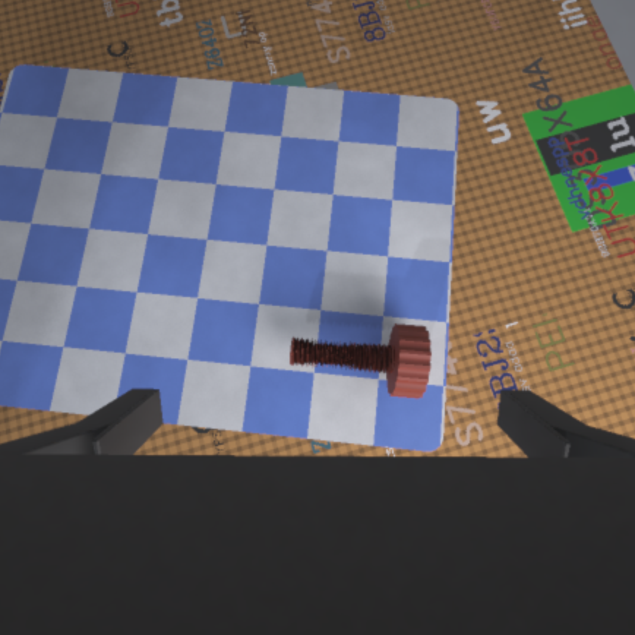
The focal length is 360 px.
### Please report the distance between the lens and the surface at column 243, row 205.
285 mm

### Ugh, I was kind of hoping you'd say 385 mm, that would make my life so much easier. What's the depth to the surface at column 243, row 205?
285 mm

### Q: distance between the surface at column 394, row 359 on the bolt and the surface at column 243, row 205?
168 mm

